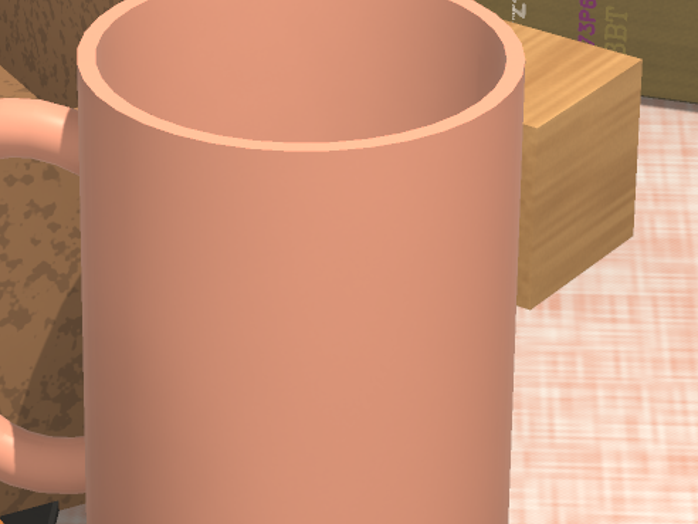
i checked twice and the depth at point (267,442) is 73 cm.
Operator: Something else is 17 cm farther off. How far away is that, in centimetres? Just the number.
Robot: 90
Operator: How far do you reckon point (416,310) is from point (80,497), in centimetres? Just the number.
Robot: 14
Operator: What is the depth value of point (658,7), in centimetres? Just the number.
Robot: 101
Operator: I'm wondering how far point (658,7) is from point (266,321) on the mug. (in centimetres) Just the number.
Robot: 32
